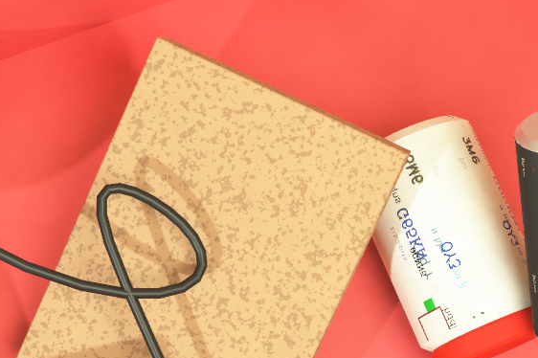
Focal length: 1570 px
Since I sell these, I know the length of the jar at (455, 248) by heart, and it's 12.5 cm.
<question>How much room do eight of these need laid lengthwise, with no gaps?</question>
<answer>100 cm.</answer>
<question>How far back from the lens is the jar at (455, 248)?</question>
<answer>About 80.8 cm.</answer>
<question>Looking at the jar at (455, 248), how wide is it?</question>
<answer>About 7.2 cm.</answer>
